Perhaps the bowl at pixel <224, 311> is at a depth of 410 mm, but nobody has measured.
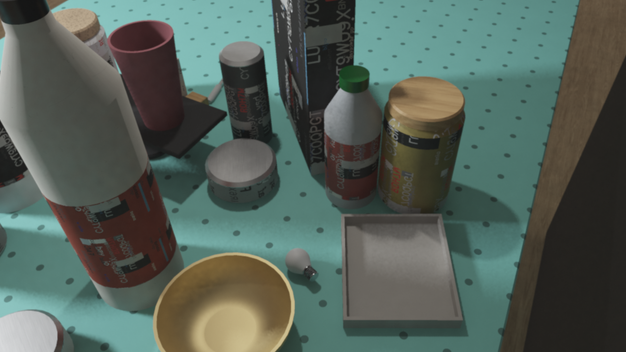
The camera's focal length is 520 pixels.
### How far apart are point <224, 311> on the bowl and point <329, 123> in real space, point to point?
The distance is about 214 mm.

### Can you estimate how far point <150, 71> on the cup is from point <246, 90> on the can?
113 mm

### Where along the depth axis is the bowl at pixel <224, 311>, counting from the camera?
I'd say 511 mm.

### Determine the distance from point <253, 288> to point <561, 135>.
They're about 1941 mm apart.

